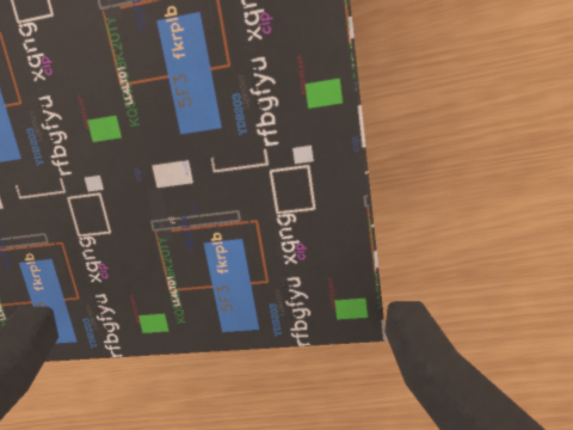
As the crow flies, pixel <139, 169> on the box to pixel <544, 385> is 225 mm.
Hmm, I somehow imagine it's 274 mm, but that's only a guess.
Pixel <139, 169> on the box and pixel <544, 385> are 225 mm apart.
